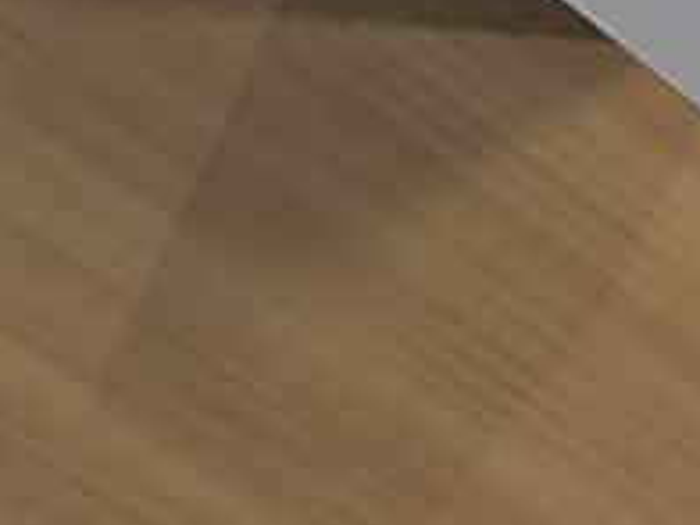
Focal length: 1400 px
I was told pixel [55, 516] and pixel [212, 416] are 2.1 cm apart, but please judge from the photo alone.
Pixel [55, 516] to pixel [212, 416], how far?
2.4 cm

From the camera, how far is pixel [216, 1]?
14.9 cm

